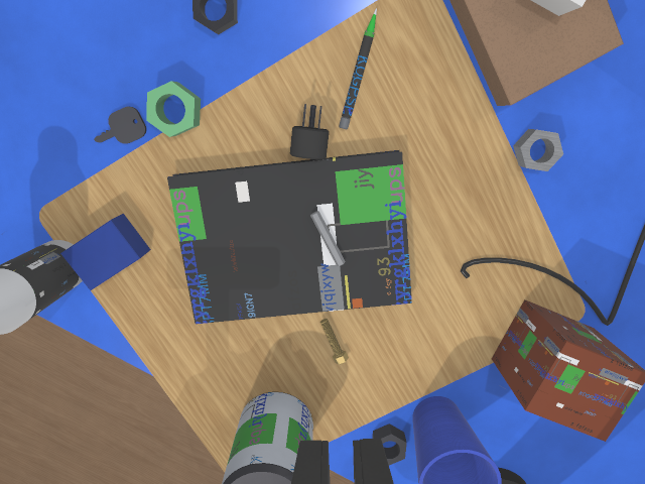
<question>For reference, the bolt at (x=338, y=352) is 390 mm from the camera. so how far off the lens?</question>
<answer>390 mm</answer>
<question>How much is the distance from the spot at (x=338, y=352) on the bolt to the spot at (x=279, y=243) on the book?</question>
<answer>101 mm</answer>
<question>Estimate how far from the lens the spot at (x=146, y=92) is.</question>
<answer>347 mm</answer>
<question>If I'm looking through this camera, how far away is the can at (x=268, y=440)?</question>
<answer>346 mm</answer>
